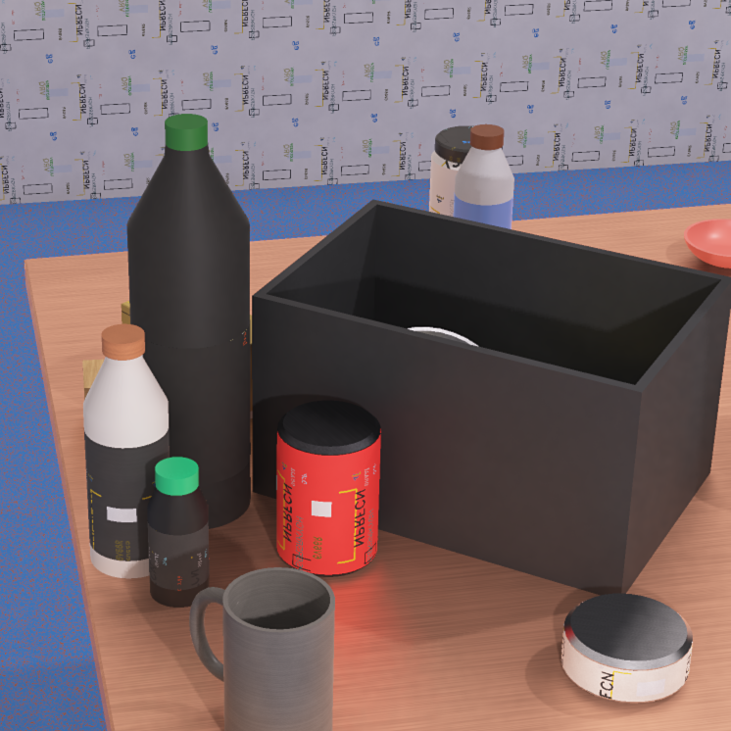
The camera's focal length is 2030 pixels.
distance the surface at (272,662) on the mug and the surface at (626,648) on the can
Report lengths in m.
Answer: 0.25 metres
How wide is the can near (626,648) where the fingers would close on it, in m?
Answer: 0.08 metres
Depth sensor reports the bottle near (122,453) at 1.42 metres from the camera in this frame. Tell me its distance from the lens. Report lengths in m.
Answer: 1.42 metres
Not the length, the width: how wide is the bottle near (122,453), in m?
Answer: 0.06 metres
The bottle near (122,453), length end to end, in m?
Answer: 0.19 metres
